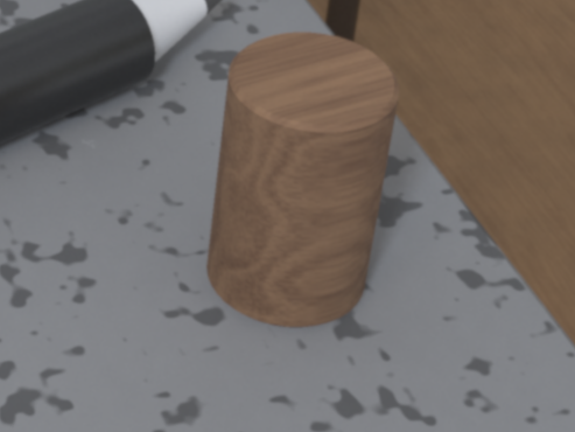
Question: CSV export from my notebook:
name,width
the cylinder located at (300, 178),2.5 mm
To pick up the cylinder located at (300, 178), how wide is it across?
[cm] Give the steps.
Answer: 2.5 mm can't be right, so I'll go by the picture.
Depth: about 30.2 cm
Edge pixels: (219, 169), (382, 190)
Apparent size = sqrt((382 - 219)^2 + (190 - 169)^2) = 164 px
Focal length: about 1950 px
True size = depth * apparent size / focal length = 30.2 * 164 / 1950 = 2.5 cm
